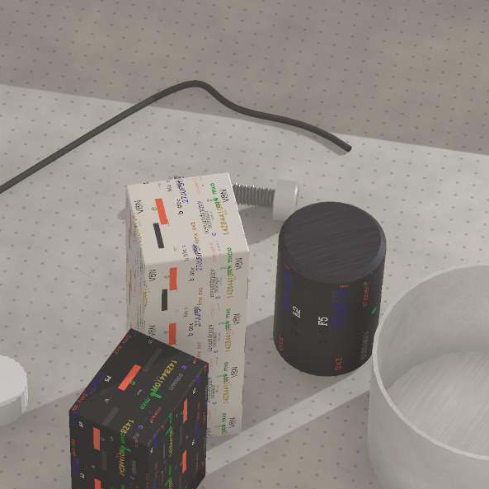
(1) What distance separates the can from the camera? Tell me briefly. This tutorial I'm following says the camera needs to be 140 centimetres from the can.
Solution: Approximately 188 centimetres.
